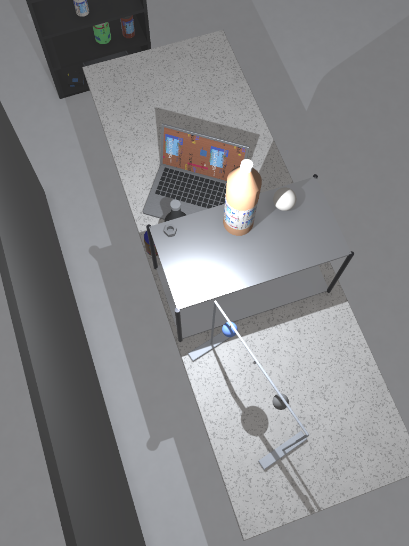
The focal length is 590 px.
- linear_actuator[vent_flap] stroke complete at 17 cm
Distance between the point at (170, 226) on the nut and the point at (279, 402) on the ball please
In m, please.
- about 0.58 metres
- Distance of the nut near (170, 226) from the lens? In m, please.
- about 1.68 metres
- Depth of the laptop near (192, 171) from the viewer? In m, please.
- about 2.1 metres
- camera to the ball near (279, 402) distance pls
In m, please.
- about 1.43 metres
